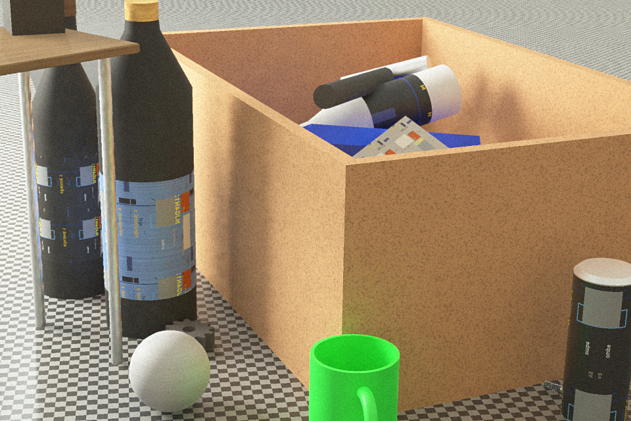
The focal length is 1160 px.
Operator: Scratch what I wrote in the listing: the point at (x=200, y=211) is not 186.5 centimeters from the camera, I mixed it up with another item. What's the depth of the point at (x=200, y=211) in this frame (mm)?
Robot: 1230 mm
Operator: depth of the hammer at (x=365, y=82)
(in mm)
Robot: 1266 mm
